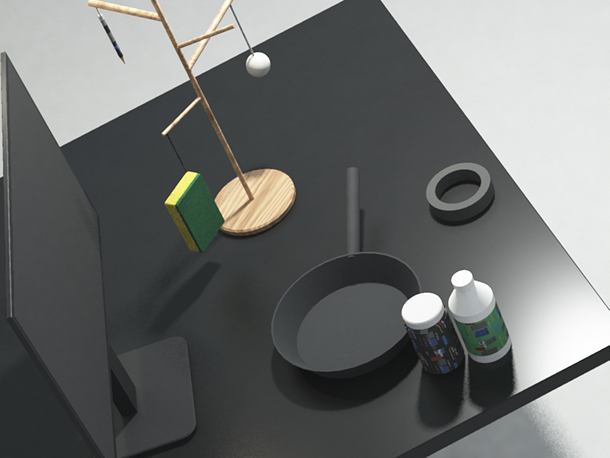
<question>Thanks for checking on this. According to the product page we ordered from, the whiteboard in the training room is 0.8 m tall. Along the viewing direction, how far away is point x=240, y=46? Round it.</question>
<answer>Approximately 4.9 m.</answer>
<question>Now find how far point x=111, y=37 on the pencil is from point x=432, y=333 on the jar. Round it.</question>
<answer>Looks like 0.7 m.</answer>
